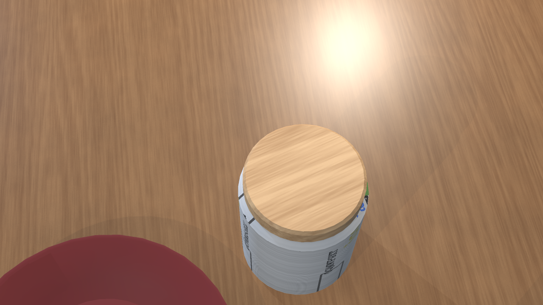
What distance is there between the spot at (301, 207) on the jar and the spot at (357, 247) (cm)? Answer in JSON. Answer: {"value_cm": 13}
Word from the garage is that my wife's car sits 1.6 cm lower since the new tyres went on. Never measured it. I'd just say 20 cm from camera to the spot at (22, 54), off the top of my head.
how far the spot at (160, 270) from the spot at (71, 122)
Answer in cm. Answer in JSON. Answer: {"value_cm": 16.6}
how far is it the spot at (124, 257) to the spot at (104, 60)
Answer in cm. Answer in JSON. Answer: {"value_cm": 20}
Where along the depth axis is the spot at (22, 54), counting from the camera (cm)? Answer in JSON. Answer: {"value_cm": 61.9}
